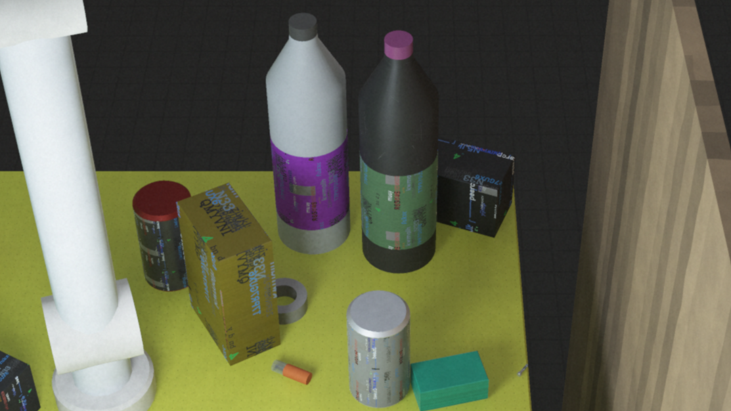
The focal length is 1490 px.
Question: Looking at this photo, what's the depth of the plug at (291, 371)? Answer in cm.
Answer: That's 163 cm.

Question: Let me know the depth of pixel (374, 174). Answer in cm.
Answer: It's 166 cm away.

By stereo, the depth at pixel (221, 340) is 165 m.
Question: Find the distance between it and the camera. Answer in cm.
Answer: That 165 m doesn't fit this picture. I'd estimate 165 cm.

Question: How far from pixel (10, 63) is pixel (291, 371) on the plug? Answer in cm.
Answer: Approximately 53 cm.

